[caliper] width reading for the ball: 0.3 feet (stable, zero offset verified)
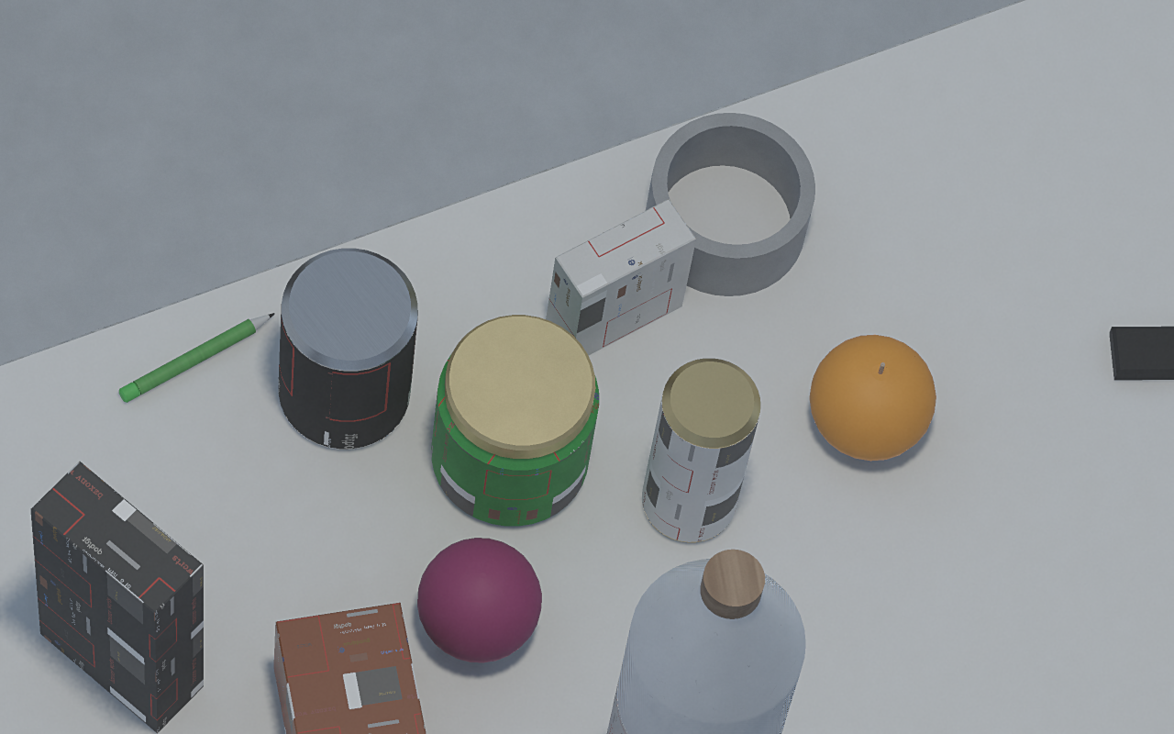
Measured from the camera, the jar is 11.3 feet away.
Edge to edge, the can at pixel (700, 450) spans 0.2 feet.
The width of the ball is 0.3 feet.
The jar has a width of 0.4 feet.
